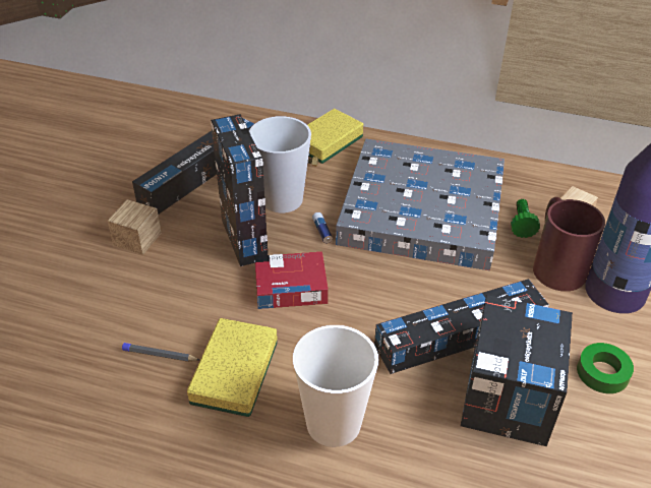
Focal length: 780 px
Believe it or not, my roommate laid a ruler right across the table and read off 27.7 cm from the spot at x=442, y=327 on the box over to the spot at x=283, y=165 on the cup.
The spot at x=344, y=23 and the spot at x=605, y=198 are 203.8 cm apart.
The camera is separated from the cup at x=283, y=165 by 93.1 cm.
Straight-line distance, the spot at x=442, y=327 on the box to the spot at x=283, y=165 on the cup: 27.7 cm.
